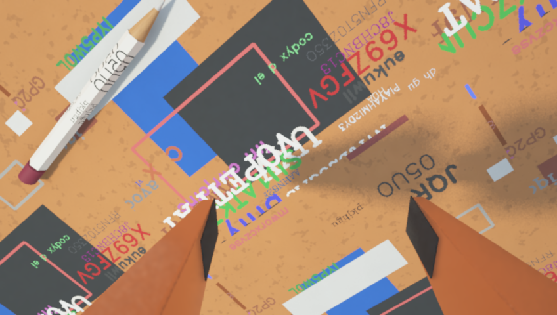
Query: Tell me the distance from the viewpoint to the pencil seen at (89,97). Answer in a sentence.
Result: Its depth is about 6.6 inches.
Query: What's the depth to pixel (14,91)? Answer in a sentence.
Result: It's roughly 6.9 inches from the lens.
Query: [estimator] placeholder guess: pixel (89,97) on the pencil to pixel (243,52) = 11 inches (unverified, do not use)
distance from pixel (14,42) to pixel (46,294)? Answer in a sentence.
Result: They're about 5.6 inches apart.
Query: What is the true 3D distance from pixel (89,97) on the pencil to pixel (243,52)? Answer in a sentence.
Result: I get 2.7 inches.
